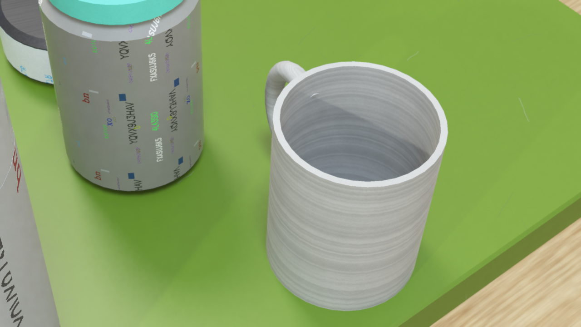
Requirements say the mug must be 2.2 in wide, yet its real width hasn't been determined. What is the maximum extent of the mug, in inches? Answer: 4.7 in.
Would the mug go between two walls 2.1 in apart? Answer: Nope.
